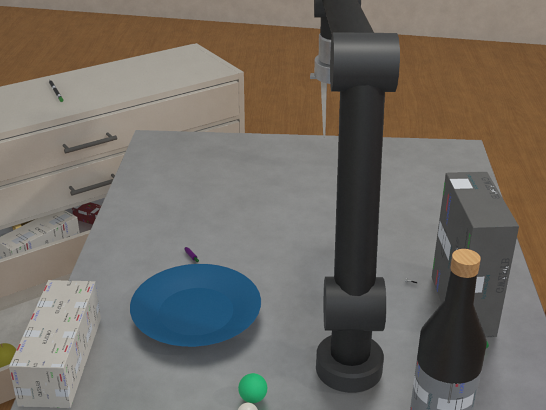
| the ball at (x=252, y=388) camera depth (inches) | 42 |
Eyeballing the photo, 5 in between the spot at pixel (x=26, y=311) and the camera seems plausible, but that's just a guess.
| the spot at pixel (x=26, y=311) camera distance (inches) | 84 |
